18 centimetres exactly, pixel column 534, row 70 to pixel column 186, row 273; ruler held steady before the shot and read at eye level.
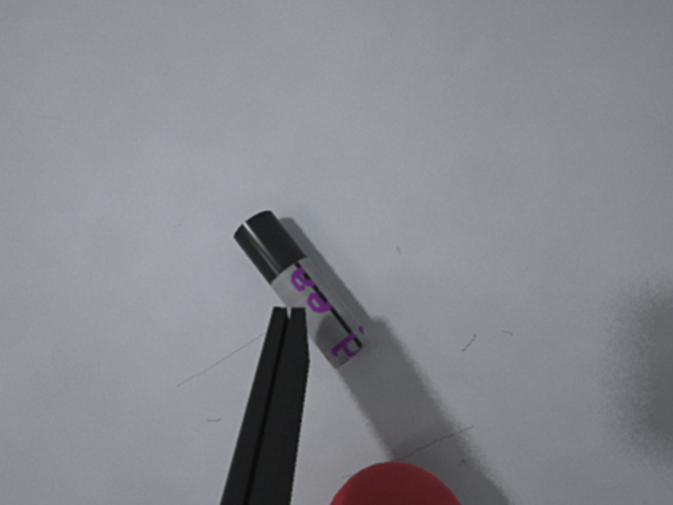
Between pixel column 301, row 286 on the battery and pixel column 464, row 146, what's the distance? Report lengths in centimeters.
As the crow flies, pixel column 301, row 286 on the battery to pixel column 464, row 146 is 9.5 centimetres.
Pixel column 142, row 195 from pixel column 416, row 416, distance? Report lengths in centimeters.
A straight line from pixel column 142, row 195 to pixel column 416, row 416 would be 15.8 centimetres long.
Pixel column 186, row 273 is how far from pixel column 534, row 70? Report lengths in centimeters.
The vector from pixel column 534, row 70 to pixel column 186, row 273 has a length of 18 centimetres.
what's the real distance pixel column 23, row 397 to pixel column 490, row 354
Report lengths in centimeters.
Going straight from pixel column 23, row 397 to pixel column 490, row 354 covers 21 centimetres.
